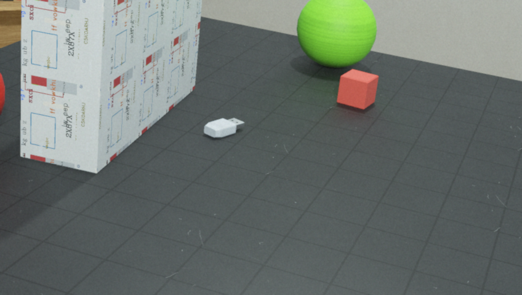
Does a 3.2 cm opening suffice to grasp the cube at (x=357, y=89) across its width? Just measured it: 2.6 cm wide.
Yes
